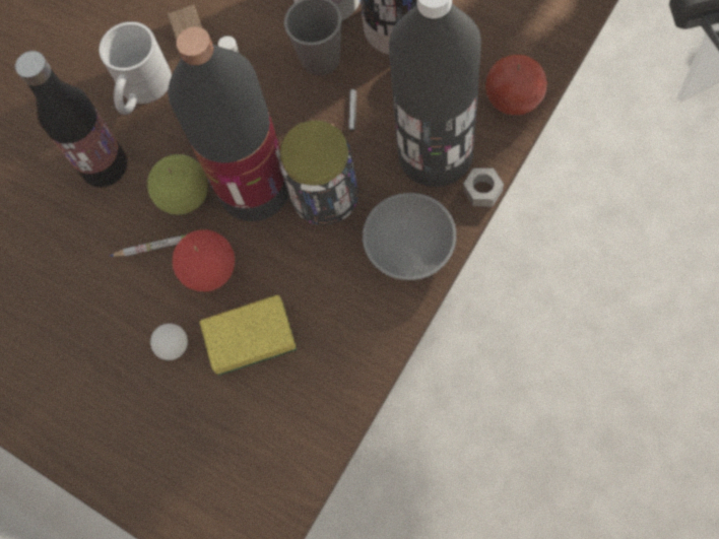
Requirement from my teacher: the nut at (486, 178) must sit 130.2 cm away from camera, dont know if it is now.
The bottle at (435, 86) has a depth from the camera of 90.9 cm.
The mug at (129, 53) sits 119 cm from the camera.
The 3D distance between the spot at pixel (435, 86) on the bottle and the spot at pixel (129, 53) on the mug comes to 46.8 cm.
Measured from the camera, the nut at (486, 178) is 110.7 cm away.
